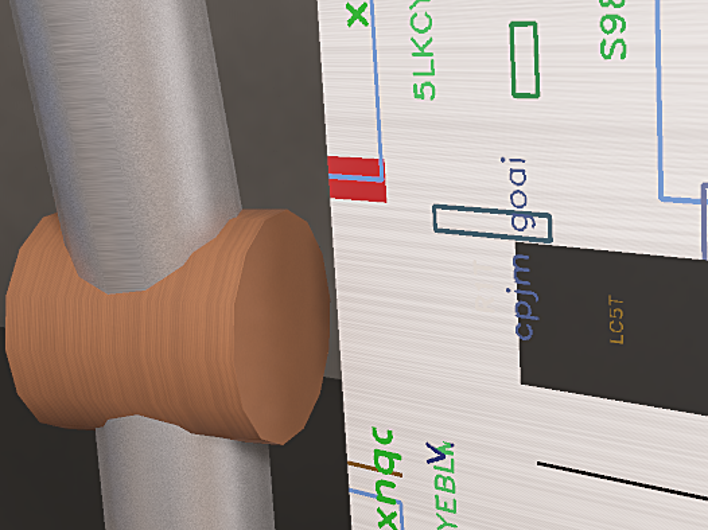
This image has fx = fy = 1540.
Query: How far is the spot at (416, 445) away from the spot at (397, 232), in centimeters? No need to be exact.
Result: 7 cm
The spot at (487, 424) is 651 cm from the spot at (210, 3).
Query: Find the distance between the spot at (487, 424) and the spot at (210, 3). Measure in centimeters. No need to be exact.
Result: 651 cm
